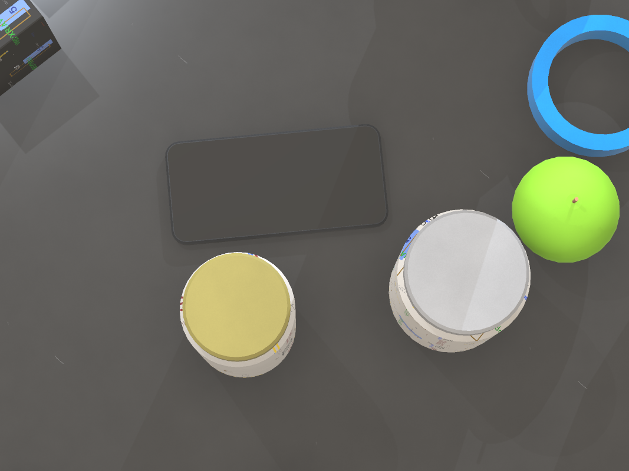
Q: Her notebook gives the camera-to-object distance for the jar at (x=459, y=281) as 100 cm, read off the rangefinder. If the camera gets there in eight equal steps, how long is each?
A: 12.5 cm
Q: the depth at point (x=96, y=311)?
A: approximately 111.8 cm
